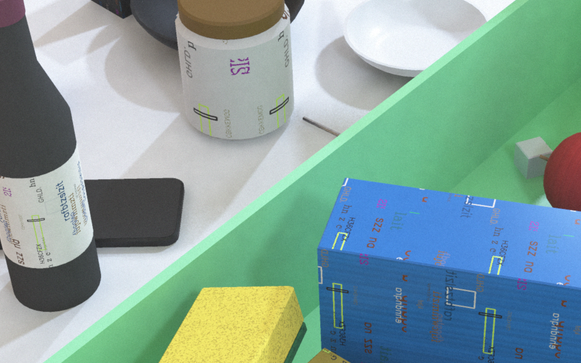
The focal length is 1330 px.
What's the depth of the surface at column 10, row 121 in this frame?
The camera sees the surface at column 10, row 121 at a depth of 79.6 cm.
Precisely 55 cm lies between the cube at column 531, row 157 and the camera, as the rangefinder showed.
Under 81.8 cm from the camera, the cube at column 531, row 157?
Yes
